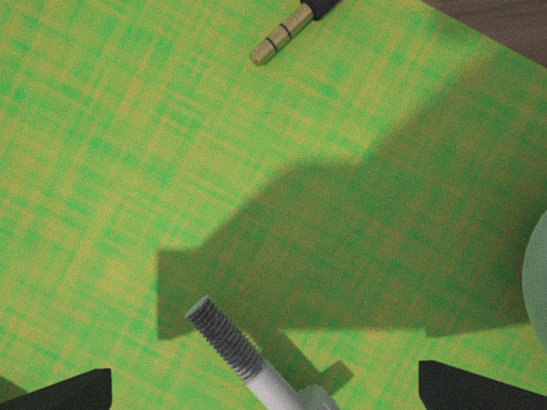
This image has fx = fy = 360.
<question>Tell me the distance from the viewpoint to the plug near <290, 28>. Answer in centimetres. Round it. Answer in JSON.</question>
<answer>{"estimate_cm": 14}</answer>
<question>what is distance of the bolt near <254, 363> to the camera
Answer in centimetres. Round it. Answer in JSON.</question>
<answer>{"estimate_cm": 13}</answer>
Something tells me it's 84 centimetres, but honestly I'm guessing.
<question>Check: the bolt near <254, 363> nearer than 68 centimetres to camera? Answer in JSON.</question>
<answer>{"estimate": true}</answer>
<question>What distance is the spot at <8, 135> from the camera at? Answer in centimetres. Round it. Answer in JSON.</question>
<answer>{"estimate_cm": 15}</answer>
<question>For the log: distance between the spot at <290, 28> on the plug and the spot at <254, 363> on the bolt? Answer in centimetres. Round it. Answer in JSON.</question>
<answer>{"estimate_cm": 13}</answer>
